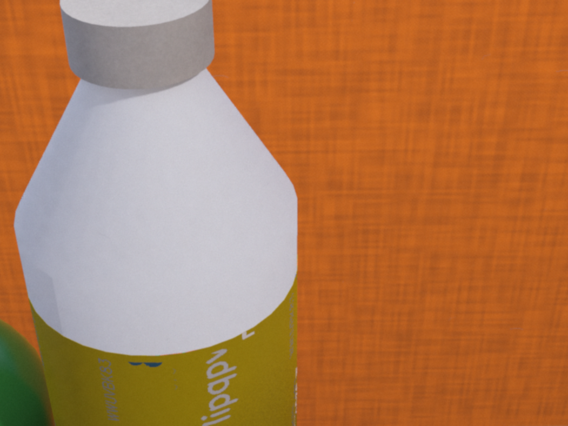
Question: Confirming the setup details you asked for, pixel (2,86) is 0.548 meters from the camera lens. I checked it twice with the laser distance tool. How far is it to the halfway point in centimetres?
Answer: Going by the figure you gave, it's 27.4 cm.

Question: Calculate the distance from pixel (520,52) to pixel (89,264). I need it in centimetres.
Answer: I get 40.5 cm.

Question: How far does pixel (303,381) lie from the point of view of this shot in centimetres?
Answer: The depth is 69.1 cm.

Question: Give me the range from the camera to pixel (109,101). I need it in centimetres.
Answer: The camera is 18.6 cm from pixel (109,101).

